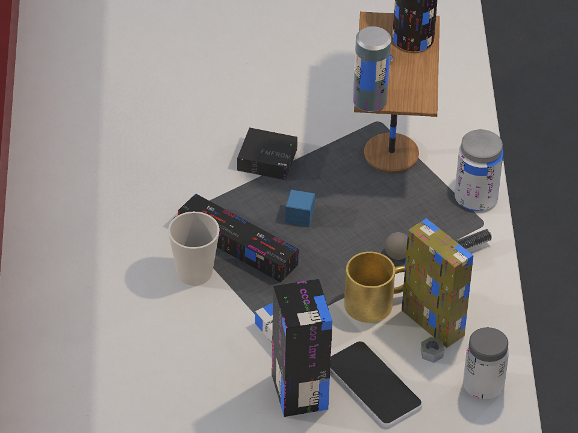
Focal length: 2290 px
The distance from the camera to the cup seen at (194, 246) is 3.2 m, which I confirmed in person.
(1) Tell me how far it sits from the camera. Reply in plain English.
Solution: It's 3.2 m away.
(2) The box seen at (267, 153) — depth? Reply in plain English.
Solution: 3.33 m from the camera.
